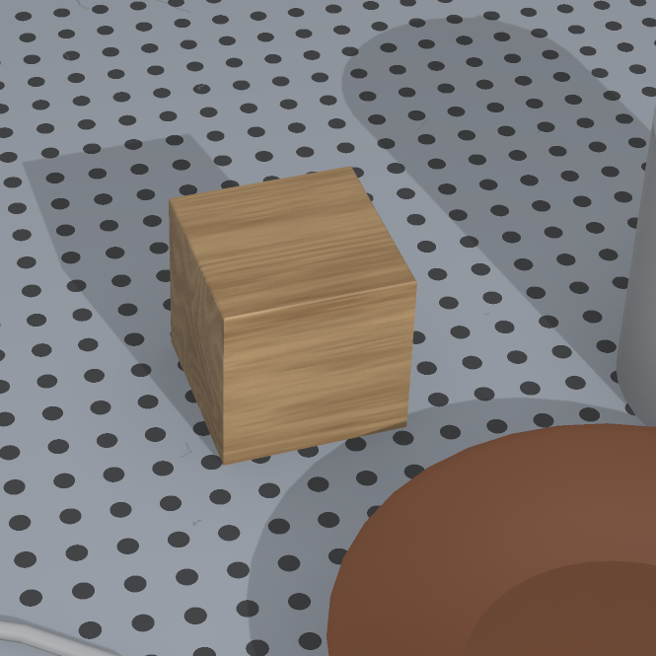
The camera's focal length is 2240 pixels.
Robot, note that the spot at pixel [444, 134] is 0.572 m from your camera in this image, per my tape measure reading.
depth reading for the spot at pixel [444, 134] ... 0.572 m
